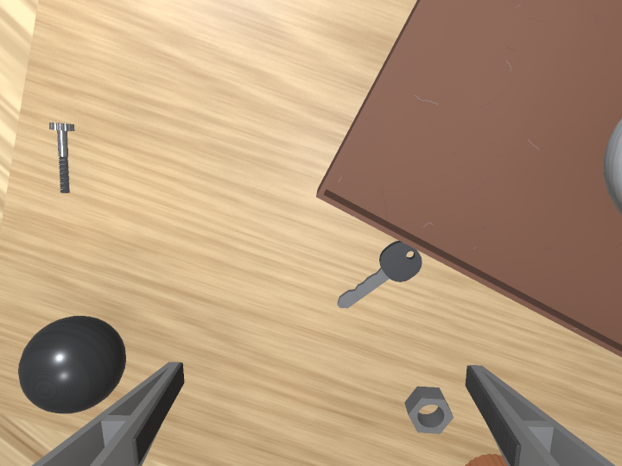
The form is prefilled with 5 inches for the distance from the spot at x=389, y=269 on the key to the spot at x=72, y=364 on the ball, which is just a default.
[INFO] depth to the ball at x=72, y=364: 6.8 inches.
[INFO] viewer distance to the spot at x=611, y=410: 8.3 inches.
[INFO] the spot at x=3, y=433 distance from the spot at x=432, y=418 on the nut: 9.1 inches.
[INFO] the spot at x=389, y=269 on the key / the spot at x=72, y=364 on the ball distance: 5.6 inches.
